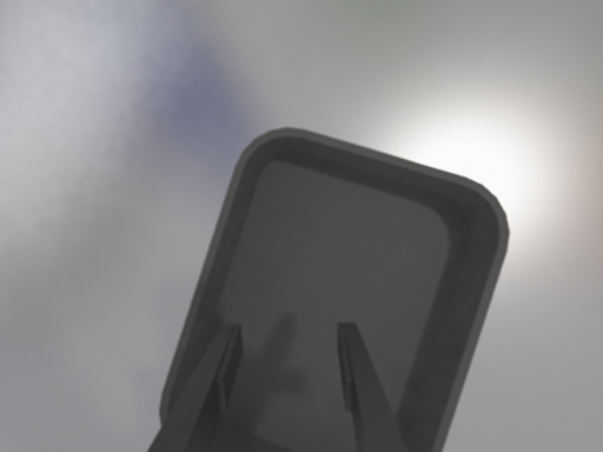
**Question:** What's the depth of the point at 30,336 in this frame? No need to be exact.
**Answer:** Approximately 28 centimeters.

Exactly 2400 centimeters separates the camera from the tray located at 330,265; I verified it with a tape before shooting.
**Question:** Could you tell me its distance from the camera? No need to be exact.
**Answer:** 2400 centimeters can't be right. It looks like about 25 centimeters.

